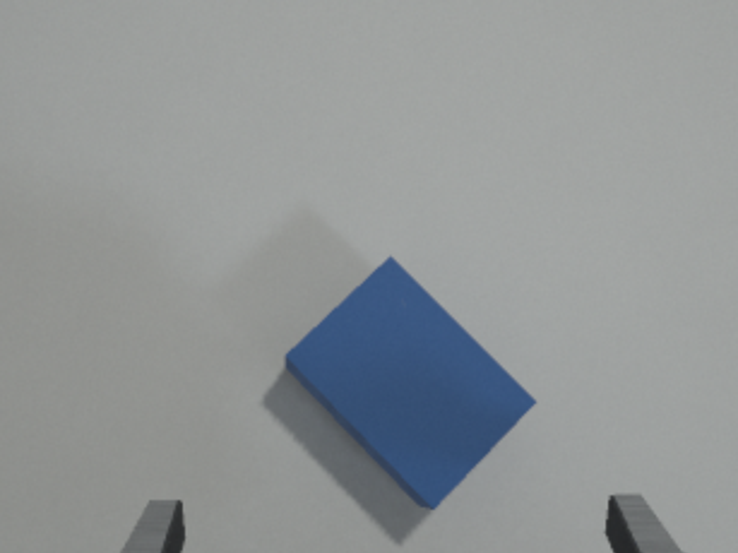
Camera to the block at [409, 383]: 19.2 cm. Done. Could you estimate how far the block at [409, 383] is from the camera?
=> 19.2 cm
